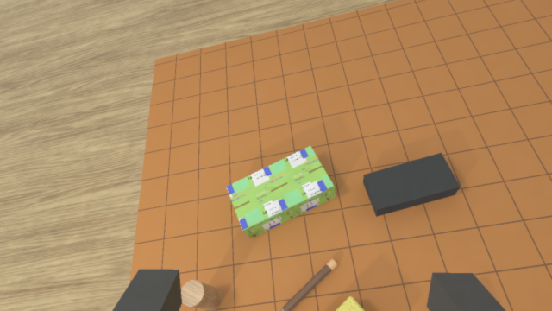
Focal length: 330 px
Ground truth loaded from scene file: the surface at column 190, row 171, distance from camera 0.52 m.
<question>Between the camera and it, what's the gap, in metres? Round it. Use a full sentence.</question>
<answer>In camera coordinates, the surface at column 190, row 171 has a depth of 0.52 m.</answer>
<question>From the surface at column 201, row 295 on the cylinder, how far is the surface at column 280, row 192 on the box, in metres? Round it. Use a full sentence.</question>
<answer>Taking depth into account, the surface at column 201, row 295 on the cylinder and the surface at column 280, row 192 on the box are 0.15 m apart.</answer>
